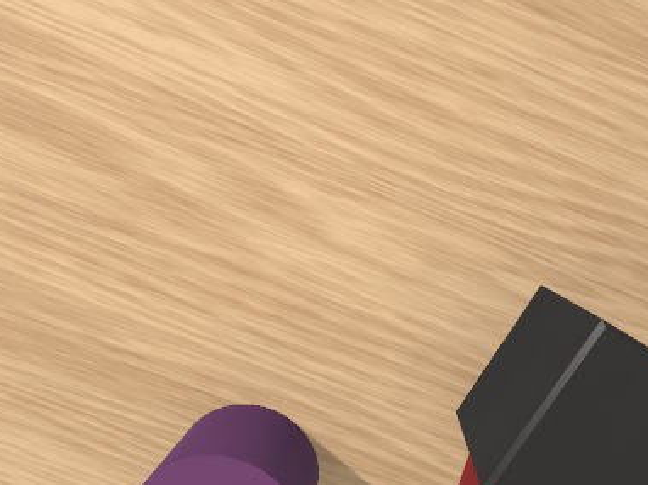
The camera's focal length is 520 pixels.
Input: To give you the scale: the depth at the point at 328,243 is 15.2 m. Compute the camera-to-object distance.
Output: I think there's been a mix-up: it looks like 15.2 cm, not 15.2 m.
